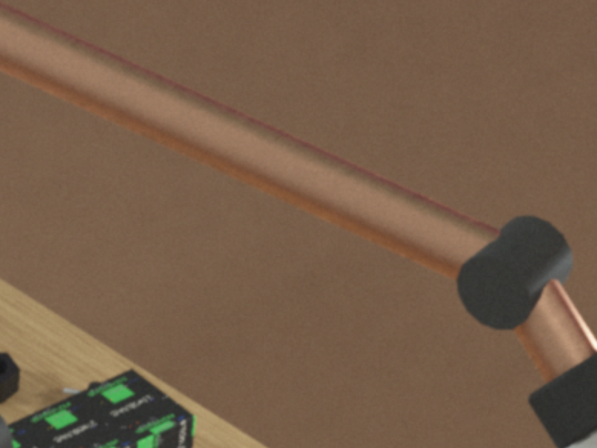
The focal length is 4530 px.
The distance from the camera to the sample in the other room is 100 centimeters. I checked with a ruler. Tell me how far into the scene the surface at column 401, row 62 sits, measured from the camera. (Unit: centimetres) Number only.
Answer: 500
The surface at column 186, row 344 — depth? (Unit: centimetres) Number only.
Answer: 453
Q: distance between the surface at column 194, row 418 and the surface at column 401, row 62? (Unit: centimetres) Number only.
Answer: 180
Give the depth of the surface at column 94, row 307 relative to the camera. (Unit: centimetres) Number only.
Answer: 457
